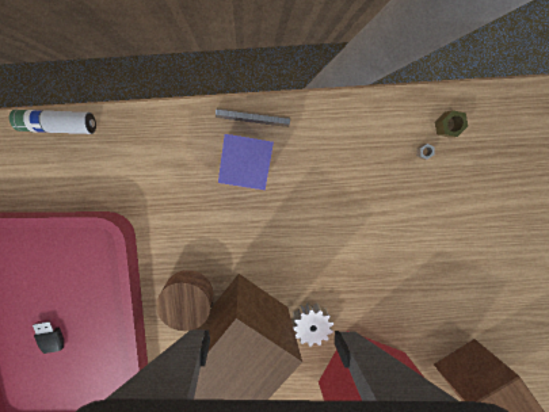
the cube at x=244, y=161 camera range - 0.17 meters
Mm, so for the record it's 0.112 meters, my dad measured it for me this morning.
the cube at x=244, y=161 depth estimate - 0.112 meters
